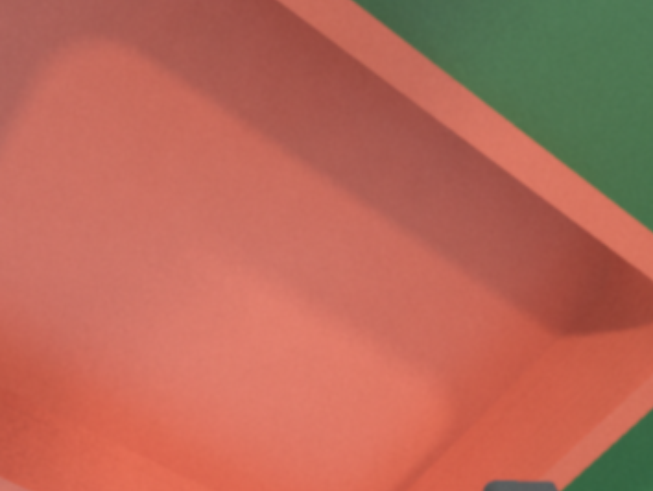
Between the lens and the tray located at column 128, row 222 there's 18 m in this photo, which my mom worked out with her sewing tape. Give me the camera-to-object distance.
About 0.167 m, going by the photo. Is 18 m a typo?
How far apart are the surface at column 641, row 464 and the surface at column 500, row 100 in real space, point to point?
0.123 m
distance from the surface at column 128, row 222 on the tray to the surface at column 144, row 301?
0.021 m
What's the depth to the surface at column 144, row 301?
0.176 m
